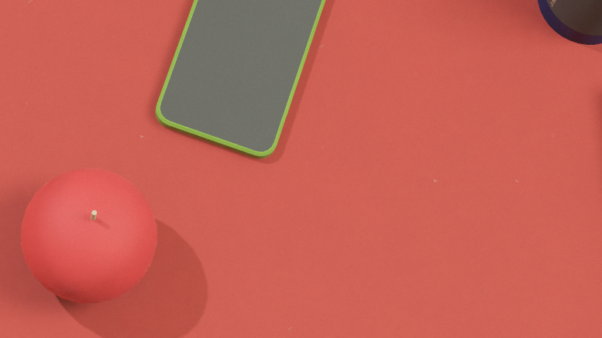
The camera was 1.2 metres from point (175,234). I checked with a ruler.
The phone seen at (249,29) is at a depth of 1.2 metres.
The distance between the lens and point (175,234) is 1.2 metres.
